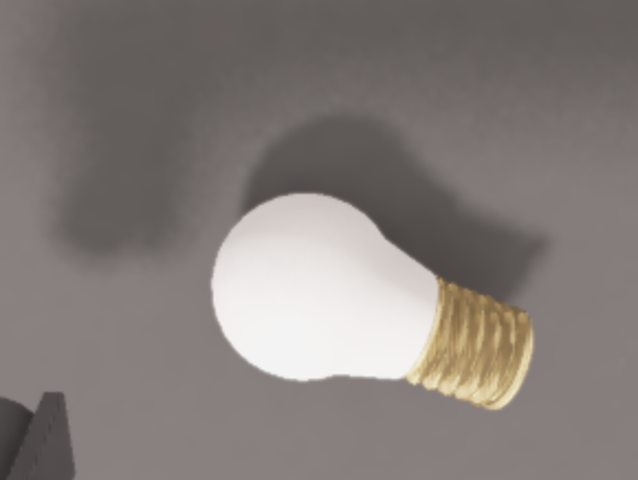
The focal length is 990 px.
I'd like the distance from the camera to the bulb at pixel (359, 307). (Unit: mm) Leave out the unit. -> 114
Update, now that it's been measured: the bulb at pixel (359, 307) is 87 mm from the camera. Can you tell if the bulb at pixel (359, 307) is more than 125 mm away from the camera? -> No.
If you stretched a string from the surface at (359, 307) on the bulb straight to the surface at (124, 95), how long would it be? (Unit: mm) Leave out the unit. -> 30
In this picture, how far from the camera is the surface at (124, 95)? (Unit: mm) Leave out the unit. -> 93
